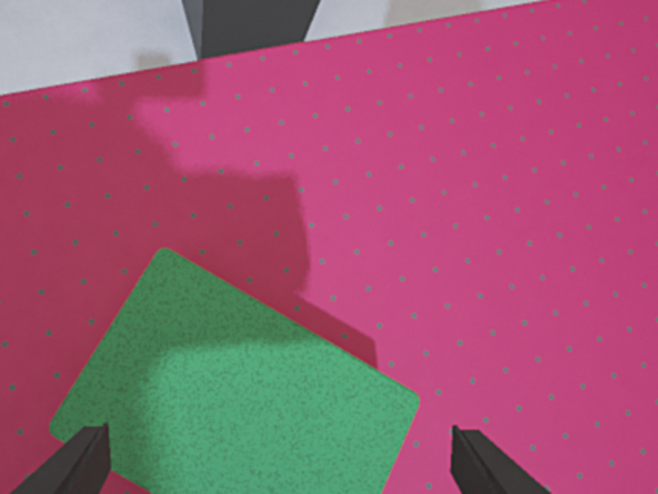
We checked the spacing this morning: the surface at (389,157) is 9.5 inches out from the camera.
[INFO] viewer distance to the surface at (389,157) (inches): 9.5
